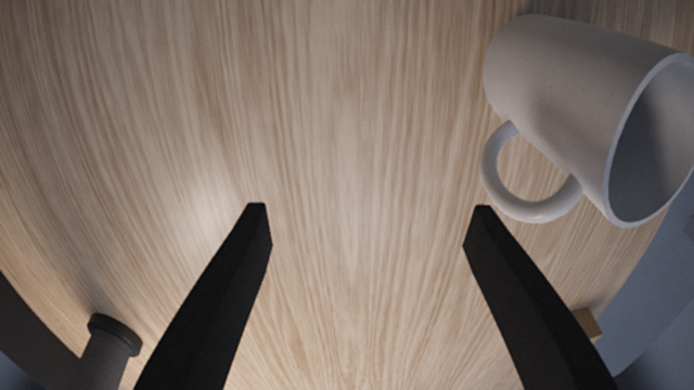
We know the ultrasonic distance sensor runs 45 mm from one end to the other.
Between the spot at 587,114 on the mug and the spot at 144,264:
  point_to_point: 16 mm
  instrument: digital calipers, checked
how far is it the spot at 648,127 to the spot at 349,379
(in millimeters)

443 mm

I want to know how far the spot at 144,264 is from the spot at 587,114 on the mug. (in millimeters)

That 16 mm doesn't fit this picture. I'd estimate 342 mm.

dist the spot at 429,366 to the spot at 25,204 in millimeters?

546 mm

